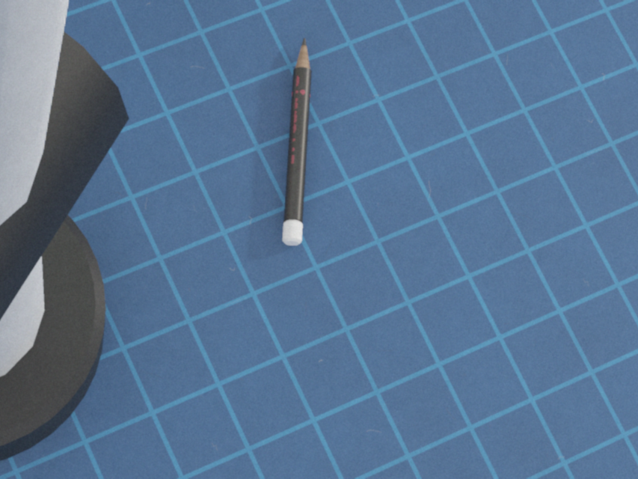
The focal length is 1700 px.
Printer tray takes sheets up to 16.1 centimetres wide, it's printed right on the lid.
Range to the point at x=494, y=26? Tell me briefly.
Seen from the camera, the point at x=494, y=26 lies at a depth of 76 centimetres.
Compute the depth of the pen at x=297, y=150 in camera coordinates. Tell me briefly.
The pen at x=297, y=150 is at a depth of 71.9 centimetres.
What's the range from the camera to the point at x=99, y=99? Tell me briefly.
The point at x=99, y=99 sits 50.8 centimetres from the camera.
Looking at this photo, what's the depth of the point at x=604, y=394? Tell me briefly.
Relative to the camera, the point at x=604, y=394 sits at a depth of 71.2 centimetres.
